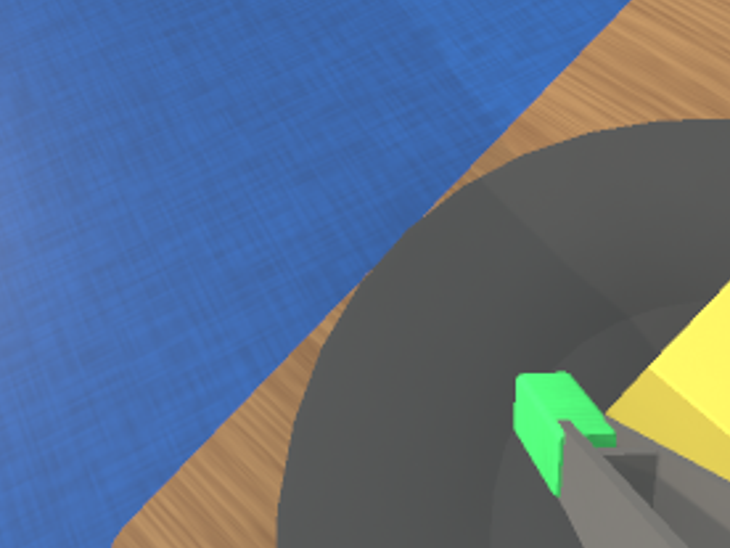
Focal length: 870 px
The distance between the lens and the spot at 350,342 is 8.8 in.
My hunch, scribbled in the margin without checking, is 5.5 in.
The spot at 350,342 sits 8.8 in from the camera.
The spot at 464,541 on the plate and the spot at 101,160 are 5.9 in apart.
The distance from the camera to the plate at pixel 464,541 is 8.4 in.
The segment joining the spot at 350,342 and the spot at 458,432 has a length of 1.3 in.
